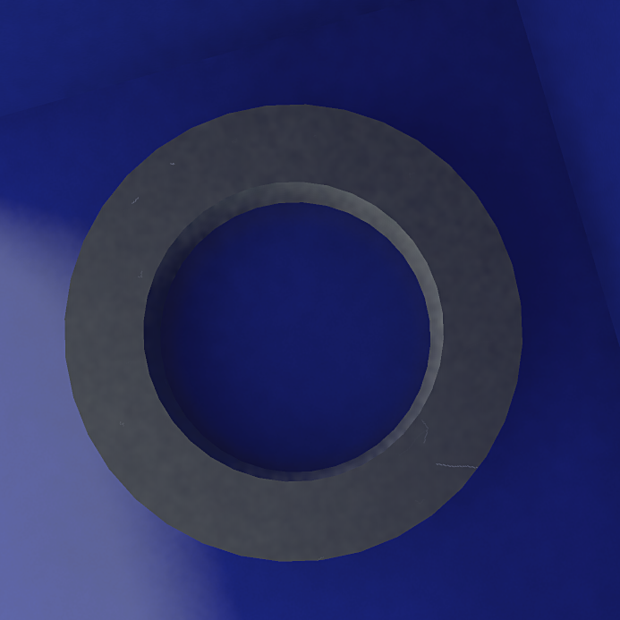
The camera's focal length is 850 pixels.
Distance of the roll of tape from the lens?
21.7cm.
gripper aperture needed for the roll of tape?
11.5cm.
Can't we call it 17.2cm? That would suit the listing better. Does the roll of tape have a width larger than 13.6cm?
No.
